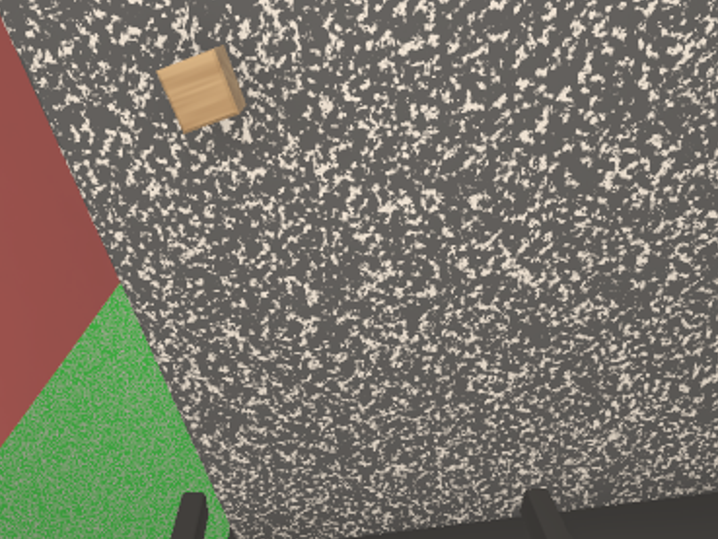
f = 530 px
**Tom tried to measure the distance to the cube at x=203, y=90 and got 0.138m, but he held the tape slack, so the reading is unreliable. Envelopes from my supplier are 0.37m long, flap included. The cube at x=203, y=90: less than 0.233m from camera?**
Yes.

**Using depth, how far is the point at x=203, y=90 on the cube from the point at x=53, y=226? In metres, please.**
0.6m.

